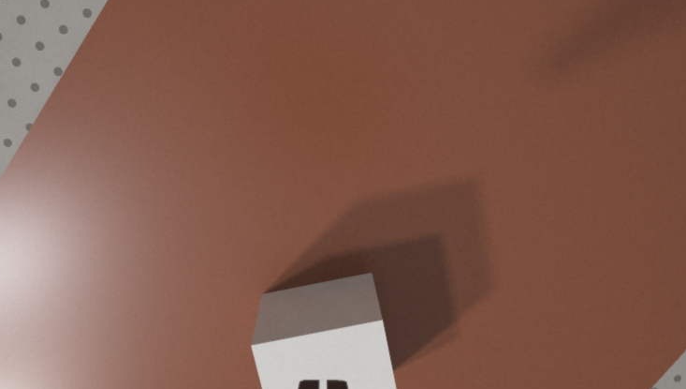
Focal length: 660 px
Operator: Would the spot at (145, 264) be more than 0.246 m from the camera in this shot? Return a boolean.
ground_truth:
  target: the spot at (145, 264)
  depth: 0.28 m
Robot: true
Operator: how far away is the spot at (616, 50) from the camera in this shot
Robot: 0.266 m
